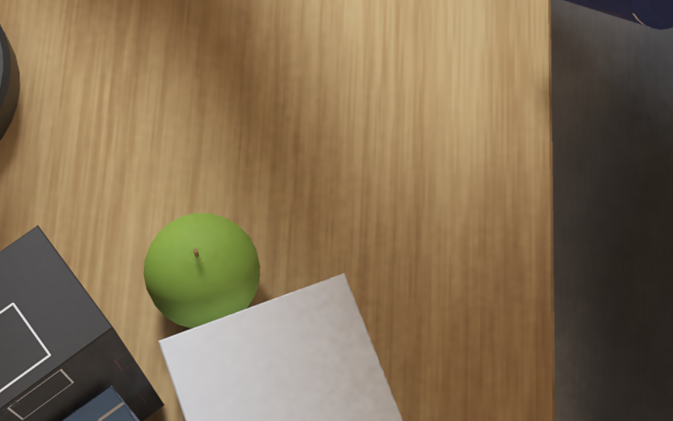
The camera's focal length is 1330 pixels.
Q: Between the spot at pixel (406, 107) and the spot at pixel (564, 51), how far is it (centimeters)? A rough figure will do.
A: 96 centimetres
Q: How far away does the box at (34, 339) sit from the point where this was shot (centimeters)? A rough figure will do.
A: 62 centimetres
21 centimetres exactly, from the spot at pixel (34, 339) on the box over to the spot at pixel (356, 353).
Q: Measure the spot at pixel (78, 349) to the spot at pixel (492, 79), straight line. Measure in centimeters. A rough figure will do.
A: 38 centimetres
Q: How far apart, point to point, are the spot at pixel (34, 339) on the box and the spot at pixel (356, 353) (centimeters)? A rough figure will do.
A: 21 centimetres
